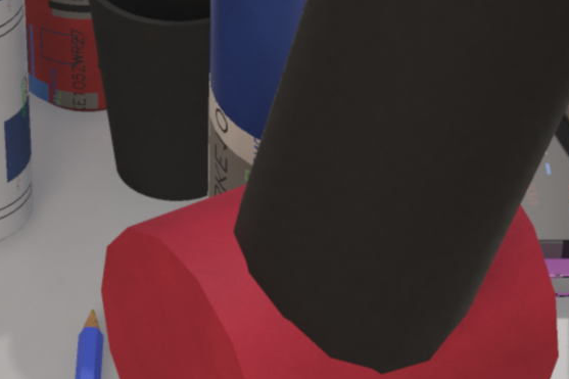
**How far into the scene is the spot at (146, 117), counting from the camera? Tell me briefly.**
Around 39.7in.

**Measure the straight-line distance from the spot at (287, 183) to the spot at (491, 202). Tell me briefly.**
~2.1in

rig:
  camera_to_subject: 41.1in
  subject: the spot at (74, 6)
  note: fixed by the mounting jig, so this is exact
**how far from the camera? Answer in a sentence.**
It's 41.1in away.

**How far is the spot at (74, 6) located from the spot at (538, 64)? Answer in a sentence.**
It comes to 18.9in.

